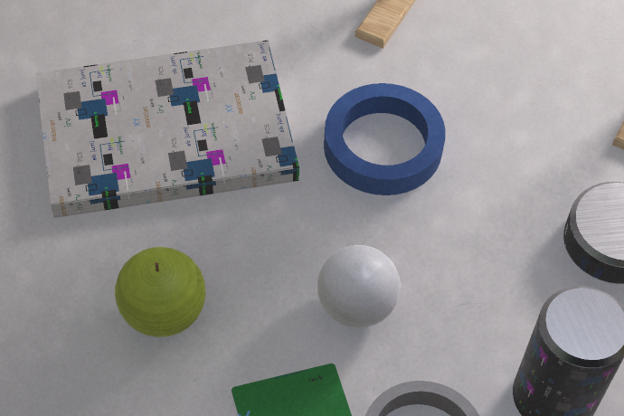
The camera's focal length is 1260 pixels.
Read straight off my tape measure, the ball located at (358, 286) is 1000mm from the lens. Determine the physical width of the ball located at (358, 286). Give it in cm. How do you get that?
Distance from the camera = 100.0 cm (as stated)
Opposite edges: (317, 286), (400, 286)
Apparent size = 400 − 317 = 83 px
Physical size = distance from the camera × apparent size / focal length = 100.0 × 83 / 1260 = 6.6 cm
